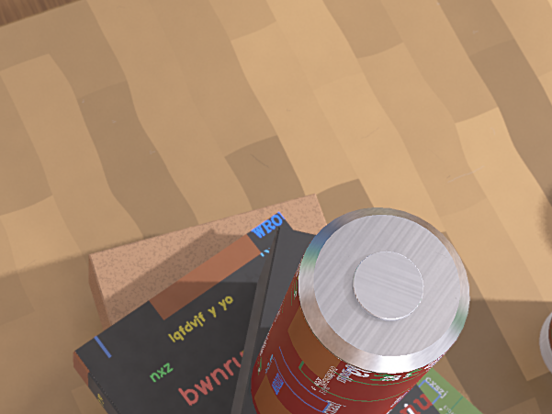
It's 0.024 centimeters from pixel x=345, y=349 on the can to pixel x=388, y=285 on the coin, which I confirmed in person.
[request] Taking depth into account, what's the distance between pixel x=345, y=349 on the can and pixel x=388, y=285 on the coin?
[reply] Roughly 2.3 centimeters. The 0.024 centimeters figure must have the wrong number or unit.
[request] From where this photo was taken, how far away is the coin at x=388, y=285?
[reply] 39.3 centimeters.
